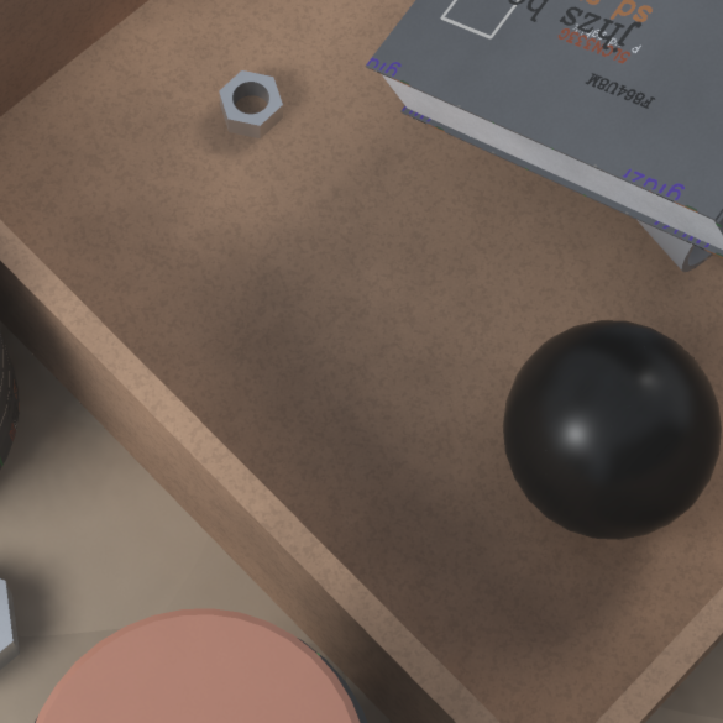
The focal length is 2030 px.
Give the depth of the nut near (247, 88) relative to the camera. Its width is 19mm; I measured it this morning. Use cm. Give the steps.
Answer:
Actual span = 1.9 cm (given)
Endpoints: (224, 113), (279, 95)
Apparent span = √((279 − 224)² + (113 − 95)²) = 58 px
Depth = focal length × actual span / apparent span = 2030 × 1.9 / 58 = 66.5 cm
